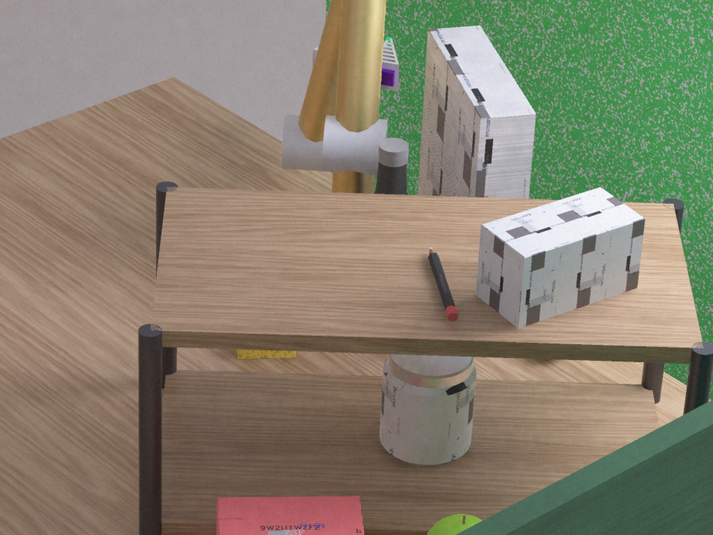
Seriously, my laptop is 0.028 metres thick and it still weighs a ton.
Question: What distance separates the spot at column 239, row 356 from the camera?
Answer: The depth is 2.7 metres.

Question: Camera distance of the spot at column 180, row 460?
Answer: It's about 2.52 metres away.

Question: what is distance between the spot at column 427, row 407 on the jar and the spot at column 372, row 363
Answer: Approximately 0.23 metres.

